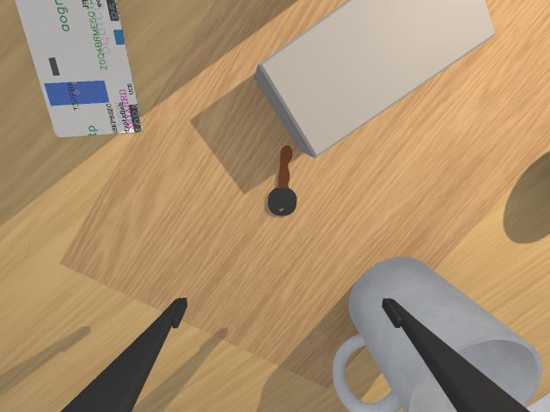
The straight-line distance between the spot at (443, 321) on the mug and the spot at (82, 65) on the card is 27 cm.
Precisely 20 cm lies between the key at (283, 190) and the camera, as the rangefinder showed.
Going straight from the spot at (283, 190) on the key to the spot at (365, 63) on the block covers 10 cm.
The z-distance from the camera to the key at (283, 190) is 20 cm.
